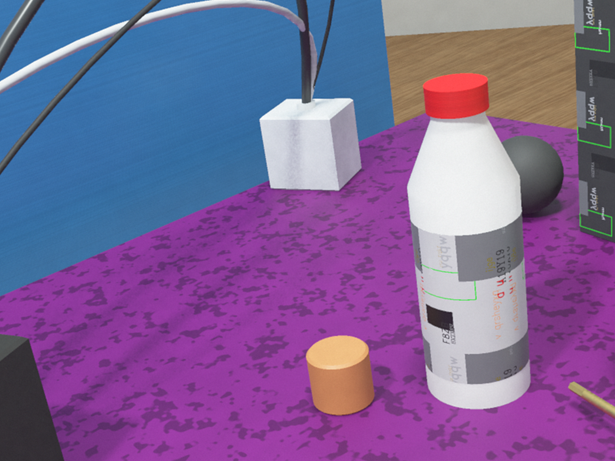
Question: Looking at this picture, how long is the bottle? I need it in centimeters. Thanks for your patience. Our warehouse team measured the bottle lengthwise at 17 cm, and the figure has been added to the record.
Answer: It's 17 cm long.

